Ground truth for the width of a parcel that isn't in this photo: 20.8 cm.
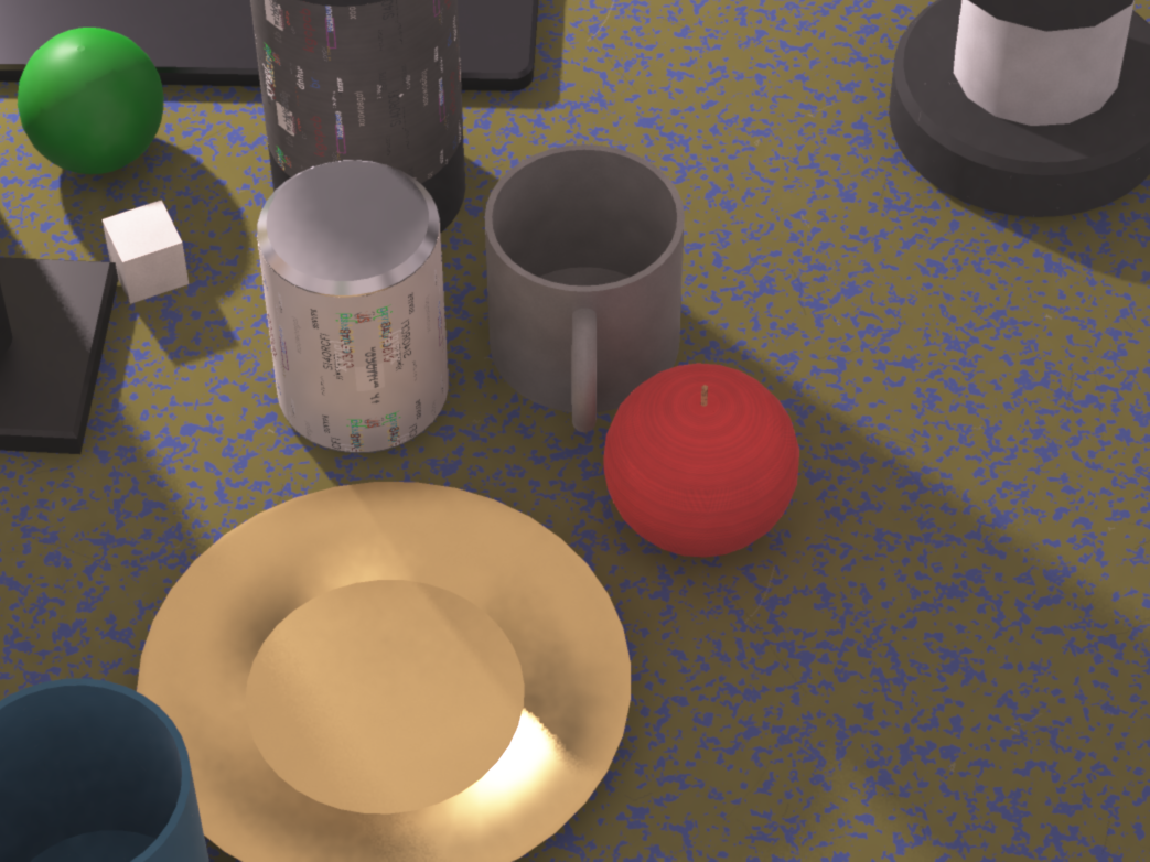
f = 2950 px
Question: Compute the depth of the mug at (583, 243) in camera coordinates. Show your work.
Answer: Actual size ≈ 8.0 cm
Edge pixels: (487, 288), (680, 288)
Size in the image = 680 - 487 = 193 px
Depth = focal length * actual size / size in the image = 2950 * 8.0 / 193 = 122.3 cm
